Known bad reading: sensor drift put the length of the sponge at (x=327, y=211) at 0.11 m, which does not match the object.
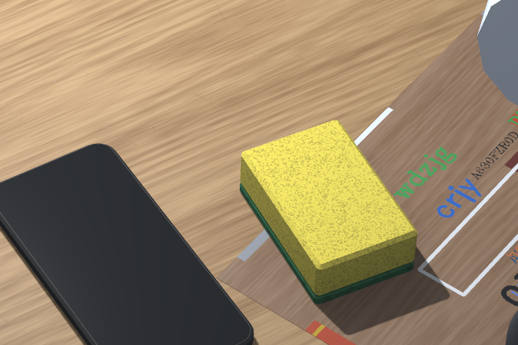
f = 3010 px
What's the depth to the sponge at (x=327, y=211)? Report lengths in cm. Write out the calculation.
Real size ≈ 9.2 cm
Opposite edges: (280, 138), (376, 283)
Size in pixels = √((376 - 280)² + (283 - 138)²) = 174 px
Distance from the camera = focal length · real size / size in pixels = 3010 · 9.2 / 174 = 159.1 cm
